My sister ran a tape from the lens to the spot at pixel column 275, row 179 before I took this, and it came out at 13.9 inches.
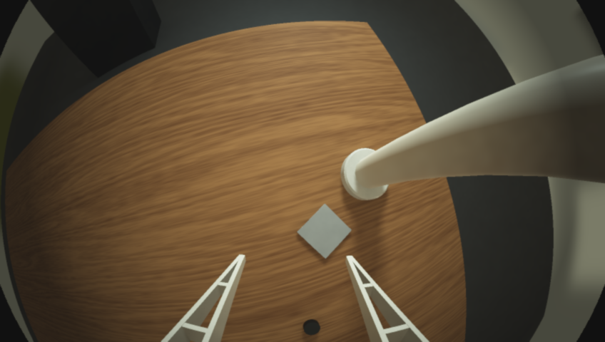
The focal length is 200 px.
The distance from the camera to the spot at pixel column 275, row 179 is 13.9 inches.
